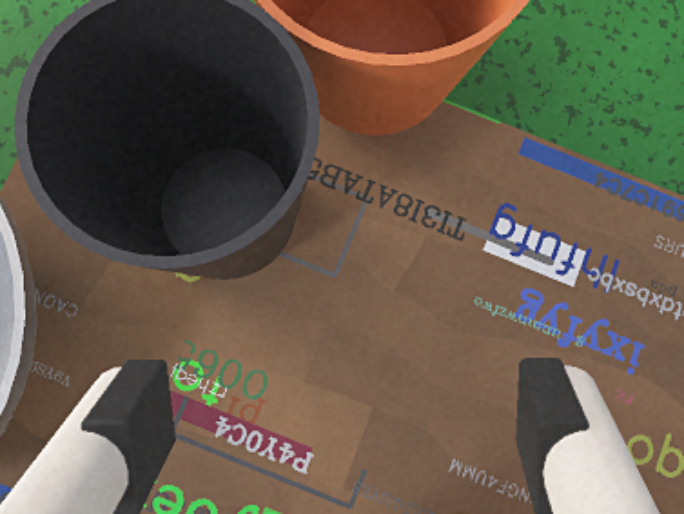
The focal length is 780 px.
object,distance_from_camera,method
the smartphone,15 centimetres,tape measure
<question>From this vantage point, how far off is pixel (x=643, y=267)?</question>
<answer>Maybe 29.8 centimetres.</answer>
